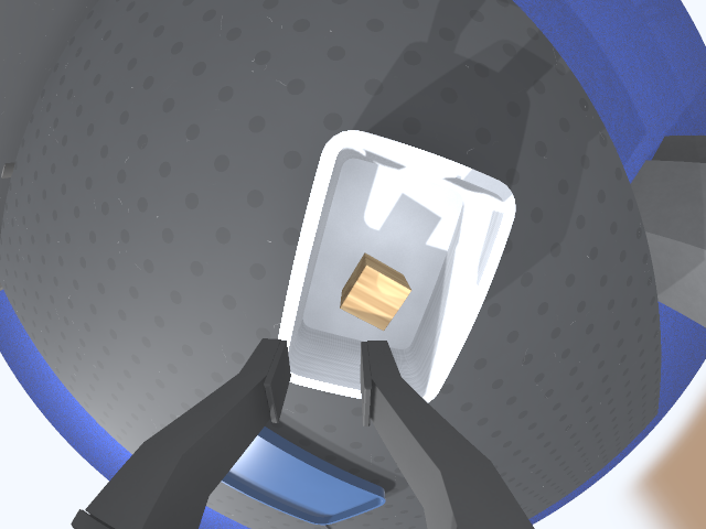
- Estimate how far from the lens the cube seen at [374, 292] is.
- 15.1 centimeters or so.
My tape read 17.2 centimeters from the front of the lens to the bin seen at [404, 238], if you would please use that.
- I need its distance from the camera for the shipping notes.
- No need to estimate: it's 17.2 centimeters.
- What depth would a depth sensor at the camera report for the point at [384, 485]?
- Depth: 25 centimeters.
